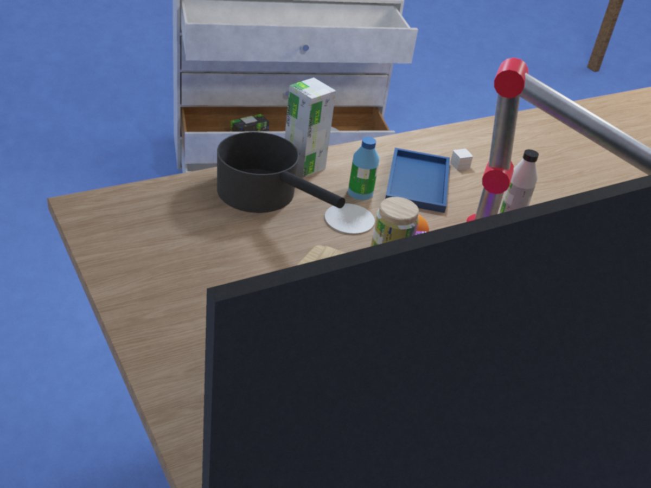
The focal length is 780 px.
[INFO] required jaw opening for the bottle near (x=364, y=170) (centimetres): 6
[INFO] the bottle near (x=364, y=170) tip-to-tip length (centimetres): 14
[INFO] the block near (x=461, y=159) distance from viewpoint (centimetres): 181
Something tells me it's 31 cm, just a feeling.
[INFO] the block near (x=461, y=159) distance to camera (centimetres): 181
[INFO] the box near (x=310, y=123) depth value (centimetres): 165
